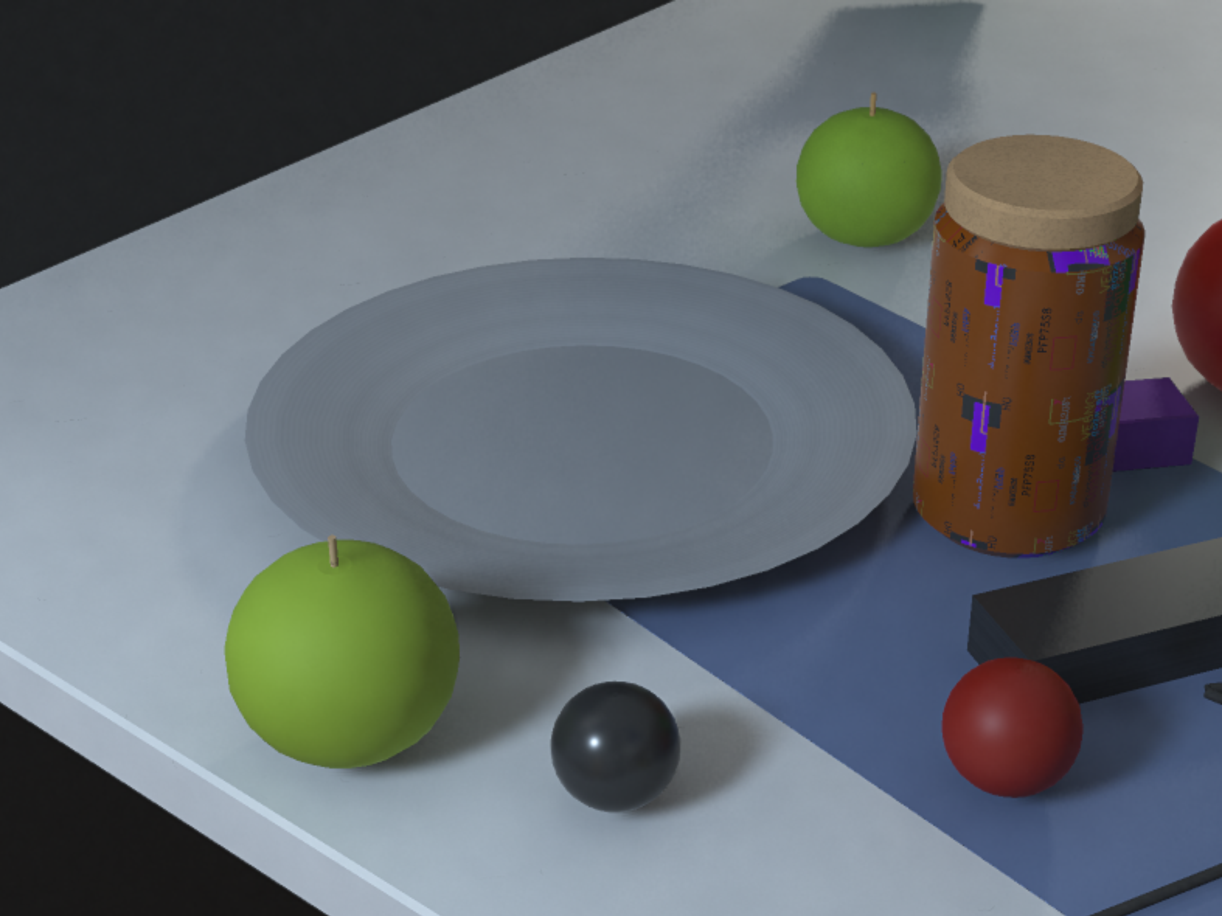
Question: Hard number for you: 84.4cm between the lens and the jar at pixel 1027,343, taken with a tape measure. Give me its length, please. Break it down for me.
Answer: Distance from the camera = 84.4 cm, as given
Edge pixels: (998, 556), (1051, 136)
Size in the image = sqrt((1051 - 998)**2 + (556 - 136)**2) = 423 px
Focal length ~ 2160 px
Real size = distance from the camera * size in the image / focal length = 84.4 * 423 / 2160 = 16.5 cm
